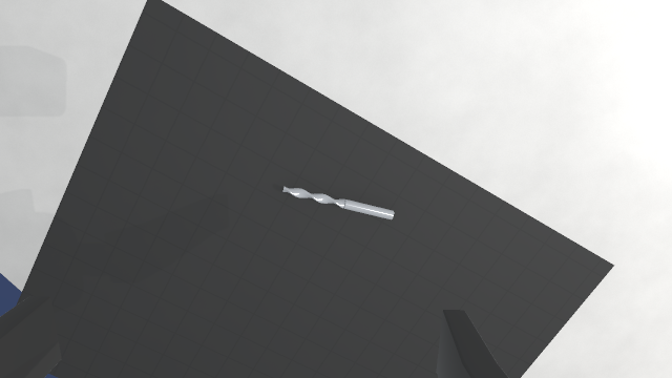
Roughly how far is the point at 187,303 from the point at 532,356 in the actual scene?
Approximately 316 mm.
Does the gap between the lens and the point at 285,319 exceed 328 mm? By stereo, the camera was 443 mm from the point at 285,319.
Yes.
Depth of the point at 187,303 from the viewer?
Approximately 436 mm.
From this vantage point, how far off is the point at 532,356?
Approximately 460 mm.
